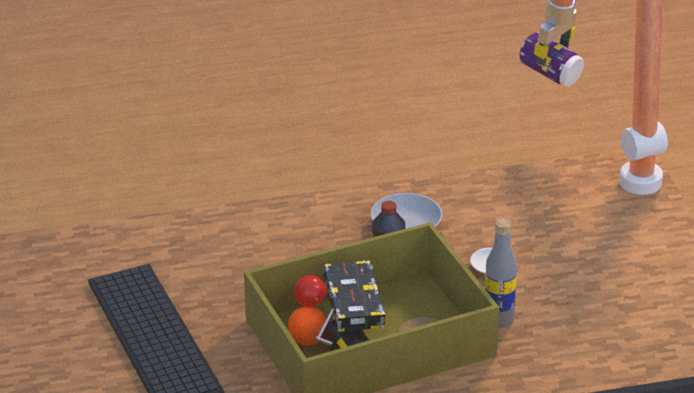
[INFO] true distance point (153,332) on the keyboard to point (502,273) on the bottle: 0.69 m
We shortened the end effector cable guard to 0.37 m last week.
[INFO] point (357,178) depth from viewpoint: 5.95 m
